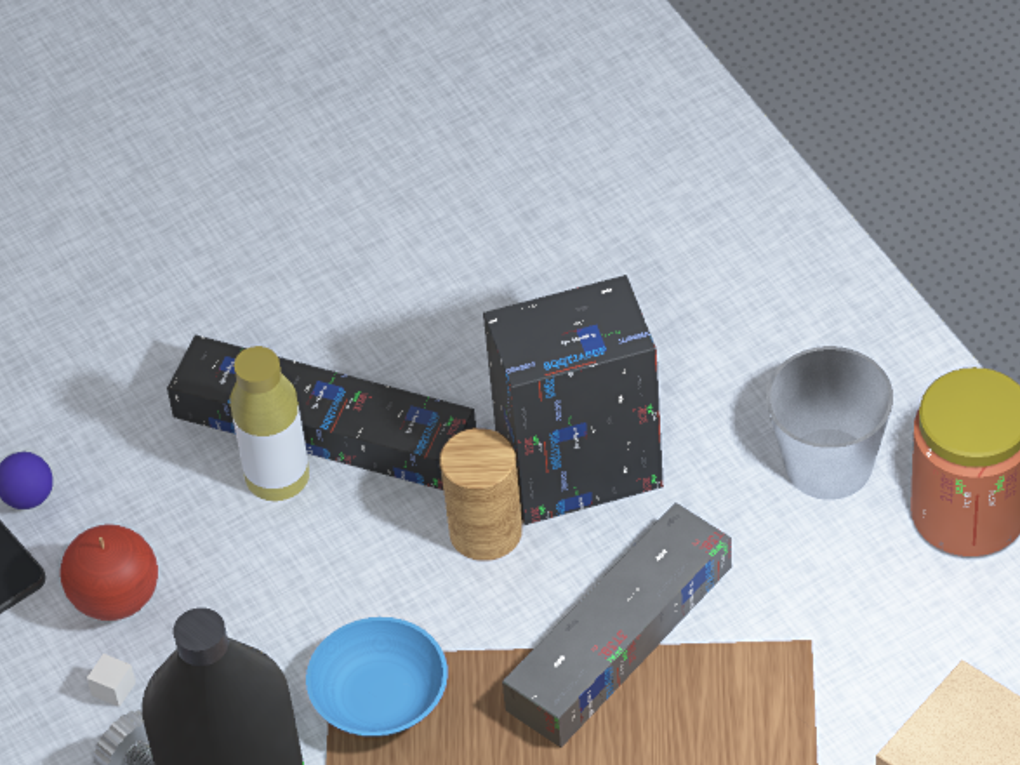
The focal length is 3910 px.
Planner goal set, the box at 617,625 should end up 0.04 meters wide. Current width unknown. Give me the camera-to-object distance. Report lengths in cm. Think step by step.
Real size ≈ 5.5 cm
Endpoints: (588, 595), (648, 652)
Apparent size = √((648 - 588)² + (652 - 595)²) = 83 px
Distance = focal length · real size / apparent size = 3910 · 5.5 / 83 = 259.1 cm
